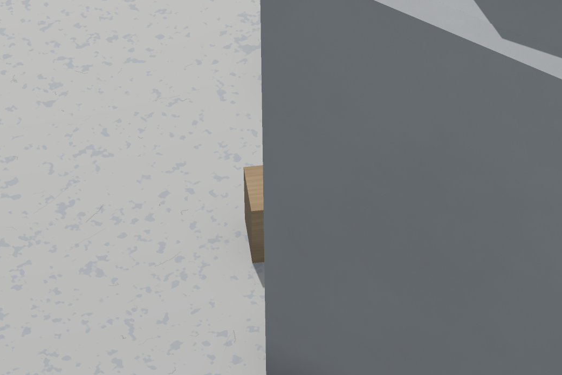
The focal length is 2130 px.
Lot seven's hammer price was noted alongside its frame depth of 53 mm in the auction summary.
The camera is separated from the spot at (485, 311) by 1089 mm.
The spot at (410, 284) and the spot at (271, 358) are 147 mm apart.
